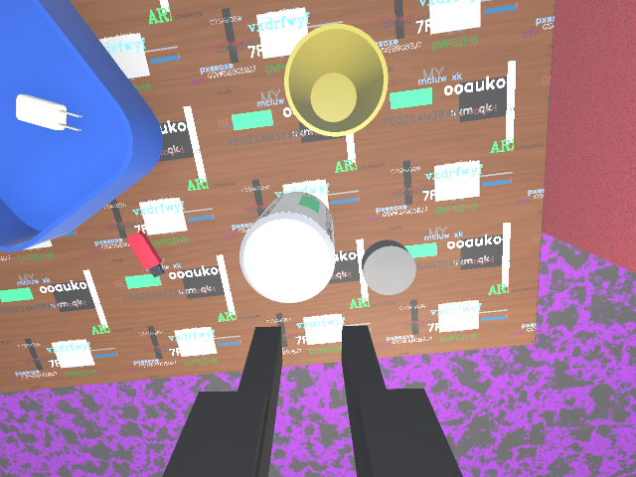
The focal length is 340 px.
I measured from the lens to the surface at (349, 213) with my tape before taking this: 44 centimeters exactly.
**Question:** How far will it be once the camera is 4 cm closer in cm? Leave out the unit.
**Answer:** 40

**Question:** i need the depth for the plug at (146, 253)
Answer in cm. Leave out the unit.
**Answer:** 45.3

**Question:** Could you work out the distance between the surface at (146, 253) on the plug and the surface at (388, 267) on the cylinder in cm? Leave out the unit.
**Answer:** 31.7

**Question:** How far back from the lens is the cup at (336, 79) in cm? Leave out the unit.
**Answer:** 39.1

